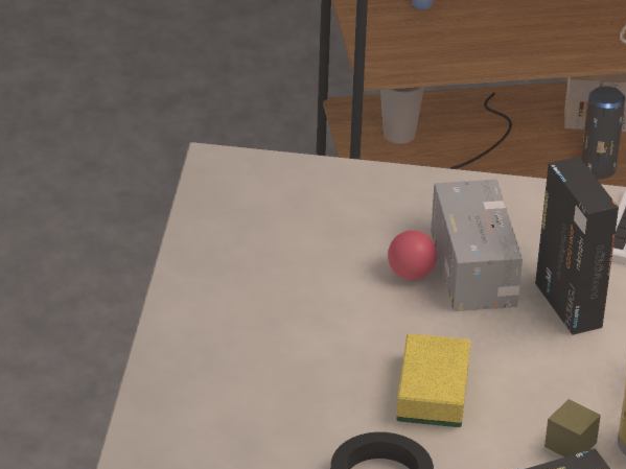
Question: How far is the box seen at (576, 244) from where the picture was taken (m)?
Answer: 2.76 meters

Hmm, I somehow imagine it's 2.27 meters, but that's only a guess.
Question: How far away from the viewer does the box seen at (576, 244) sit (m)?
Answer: 2.76 meters

